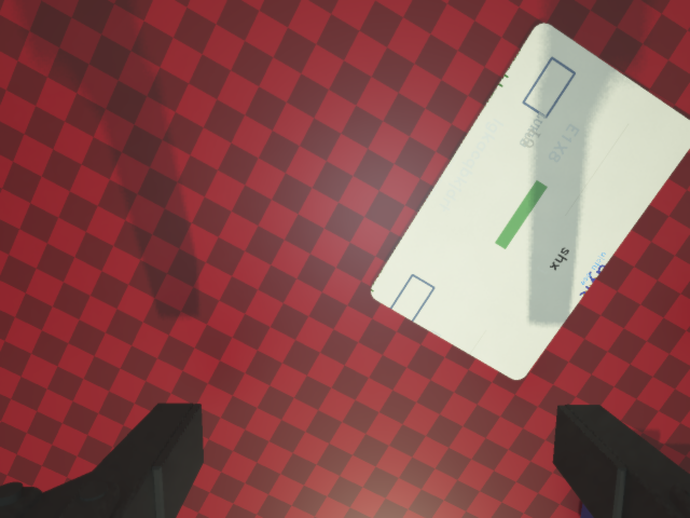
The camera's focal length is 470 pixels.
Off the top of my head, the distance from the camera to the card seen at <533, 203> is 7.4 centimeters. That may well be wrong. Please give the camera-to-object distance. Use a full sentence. Along the camera's viewing axis, the card seen at <533, 203> is 13.1 centimeters out.
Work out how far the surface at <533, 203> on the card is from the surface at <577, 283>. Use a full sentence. Going straight from the surface at <533, 203> on the card to the surface at <577, 283> covers 2.7 centimeters.
